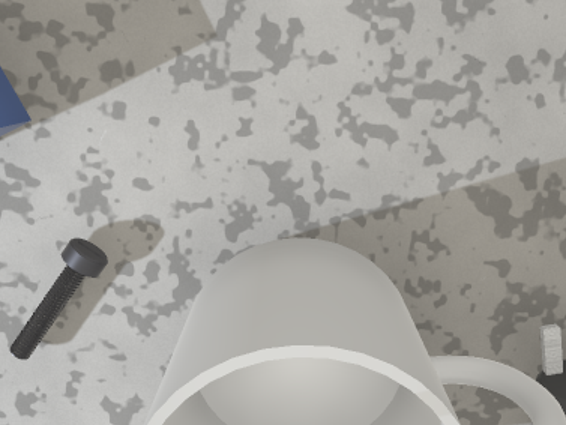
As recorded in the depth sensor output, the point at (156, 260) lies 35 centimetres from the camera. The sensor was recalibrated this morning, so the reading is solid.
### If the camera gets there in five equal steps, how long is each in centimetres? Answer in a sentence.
Going by the figure you gave, it's 7 centimetres.

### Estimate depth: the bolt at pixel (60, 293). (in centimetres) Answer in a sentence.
The camera is 34 centimetres from the bolt at pixel (60, 293).

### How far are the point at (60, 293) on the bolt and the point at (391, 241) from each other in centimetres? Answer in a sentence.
It comes to 16 centimetres.

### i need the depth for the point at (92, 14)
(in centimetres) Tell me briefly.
33 centimetres.

